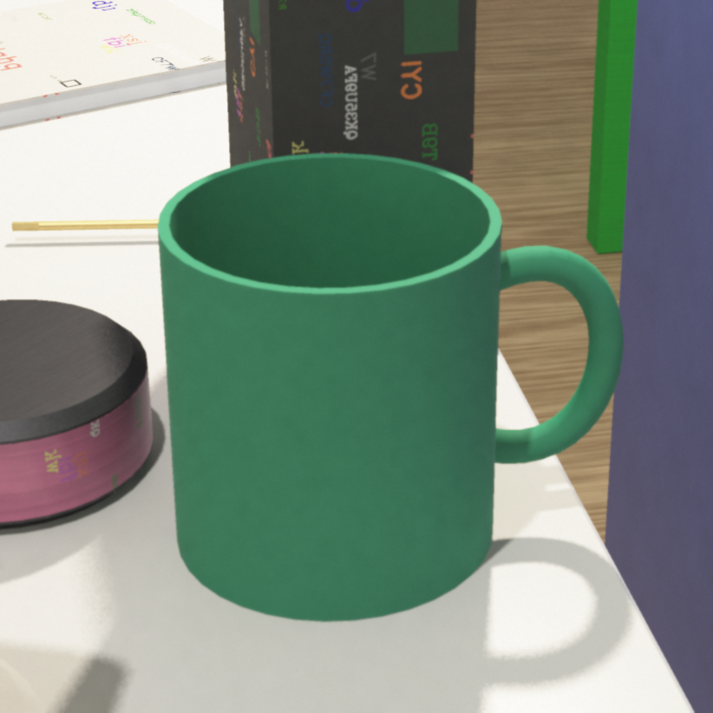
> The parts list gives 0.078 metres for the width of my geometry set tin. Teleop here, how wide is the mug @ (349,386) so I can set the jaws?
0.125 metres
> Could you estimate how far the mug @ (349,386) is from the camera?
Somewhere near 0.473 metres.
